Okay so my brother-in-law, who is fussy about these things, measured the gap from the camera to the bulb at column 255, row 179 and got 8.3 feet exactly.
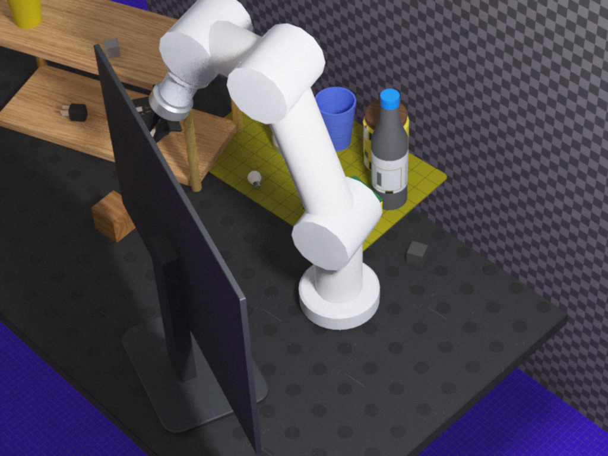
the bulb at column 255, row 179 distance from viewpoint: 8.3 feet
